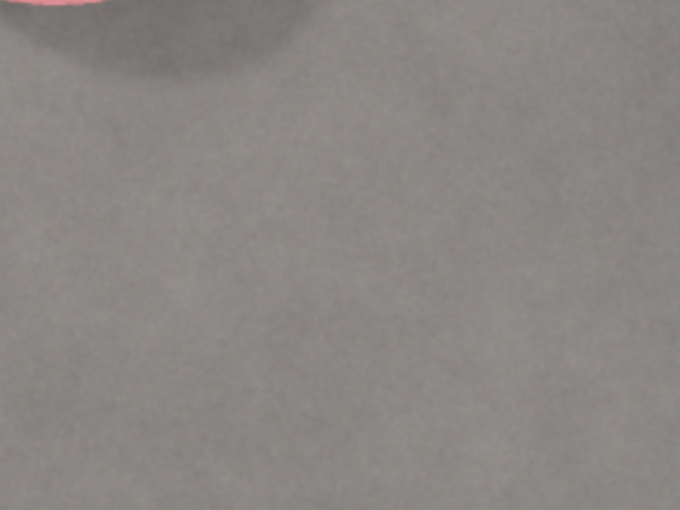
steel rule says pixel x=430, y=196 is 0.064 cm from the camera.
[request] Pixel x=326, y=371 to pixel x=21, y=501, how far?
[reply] Roughly 9.5 cm
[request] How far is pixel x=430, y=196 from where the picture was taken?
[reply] That 0.064 cm doesn't fit this picture. I'd estimate 20.2 cm.
